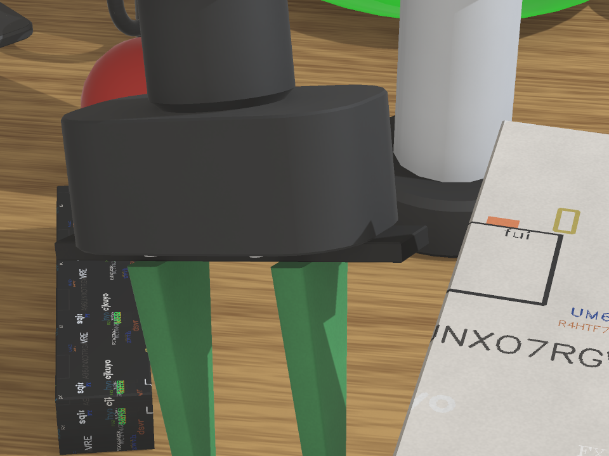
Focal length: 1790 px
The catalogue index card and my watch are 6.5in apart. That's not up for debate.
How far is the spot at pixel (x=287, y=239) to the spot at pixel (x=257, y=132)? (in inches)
About 1.2in, straight-line.

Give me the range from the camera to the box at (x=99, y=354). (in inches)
Around 31.6in.

